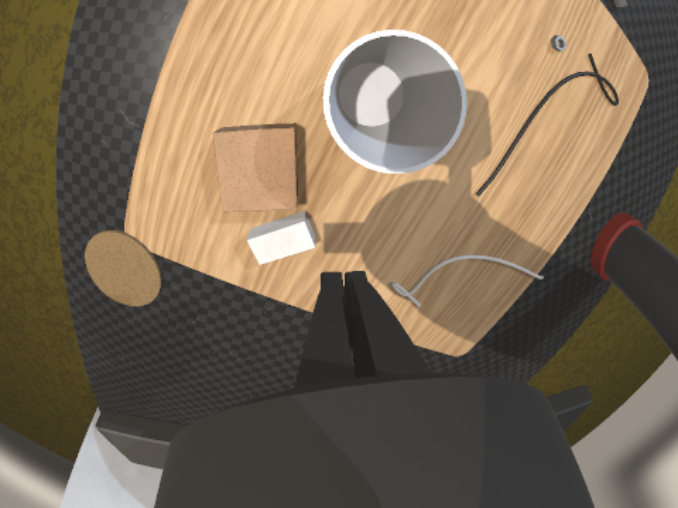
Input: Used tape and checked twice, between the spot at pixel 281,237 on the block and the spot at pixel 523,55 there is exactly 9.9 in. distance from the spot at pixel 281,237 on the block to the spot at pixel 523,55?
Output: 9.9 in
